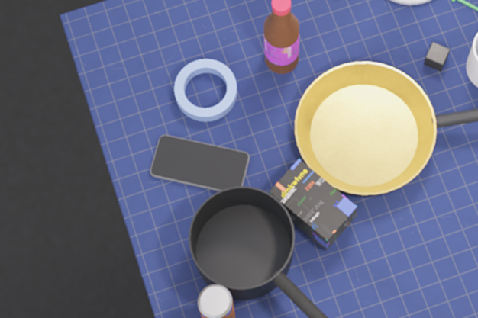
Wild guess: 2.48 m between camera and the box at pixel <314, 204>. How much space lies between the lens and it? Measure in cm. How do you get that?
Real span ≈ 13.4 cm
Edges: (281, 178), (344, 230)
Span in the image = √((344 − 281)² + (230 − 178)²) = 82 px
Focal length ≈ 1260 px
Distance = focal length × real span ÷ span in the image = 1260 × 13.4 ÷ 82 = 205.9 cm
